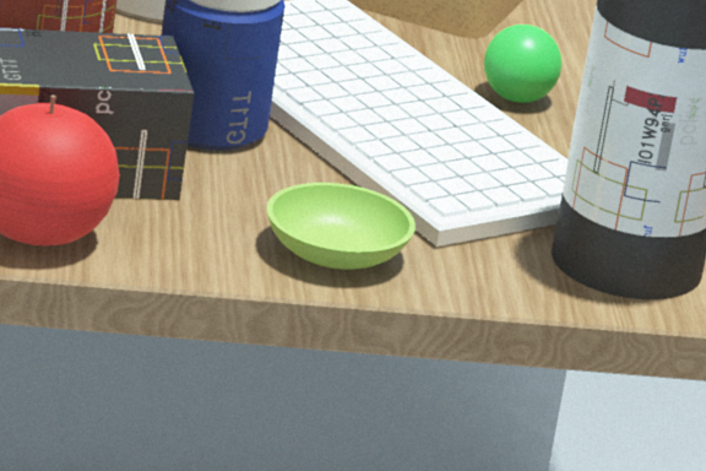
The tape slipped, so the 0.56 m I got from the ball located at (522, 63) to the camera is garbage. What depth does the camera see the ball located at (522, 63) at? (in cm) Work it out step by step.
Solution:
Actual size ~ 4.8 cm
Edges: (484, 63), (561, 63)
Apparent size = 561 - 484 = 77 px
Focal length ~ 3420 px
Depth = focal length * actual size / apparent size = 3420 * 4.8 / 77 = 213.2 cm
